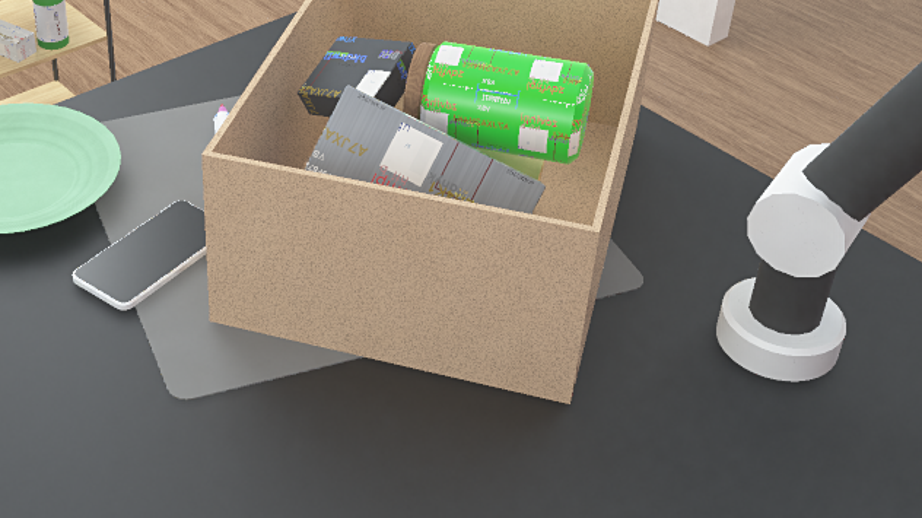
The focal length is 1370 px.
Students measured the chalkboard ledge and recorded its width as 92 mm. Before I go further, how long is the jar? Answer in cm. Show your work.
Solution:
Distance ≈ 109.6 cm
Edge pixels: (406, 85), (587, 115)
Span in the image = √((587 − 406)² + (115 − 85)²) = 183 px
Actual span = distance × span in the image / focal length = 109.6 × 183 / 1370 = 14.6 cm
